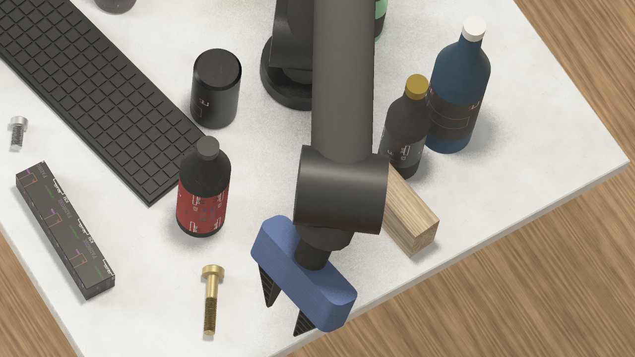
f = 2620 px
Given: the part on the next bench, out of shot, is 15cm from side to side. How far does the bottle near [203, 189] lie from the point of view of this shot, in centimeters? approximately 345cm
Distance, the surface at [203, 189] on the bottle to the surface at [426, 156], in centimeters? approximately 38cm
